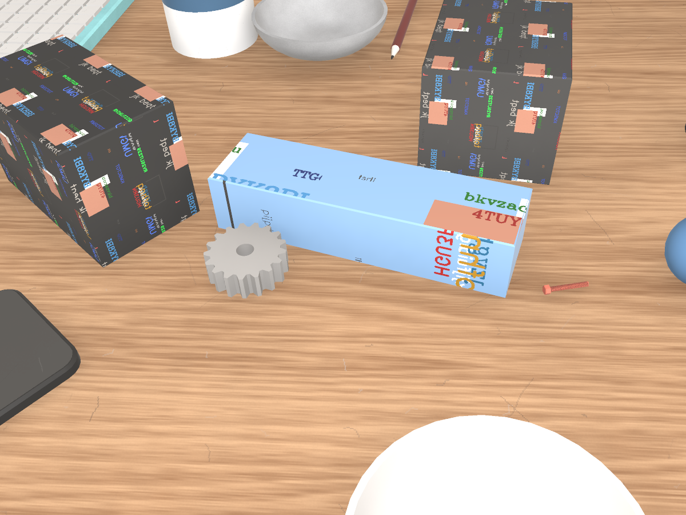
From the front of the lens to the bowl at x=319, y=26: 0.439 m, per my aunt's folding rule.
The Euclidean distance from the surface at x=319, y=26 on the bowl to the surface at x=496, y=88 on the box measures 0.19 m.
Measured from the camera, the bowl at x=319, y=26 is 0.439 m away.
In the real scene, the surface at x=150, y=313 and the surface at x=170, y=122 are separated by 0.078 m, point to point.
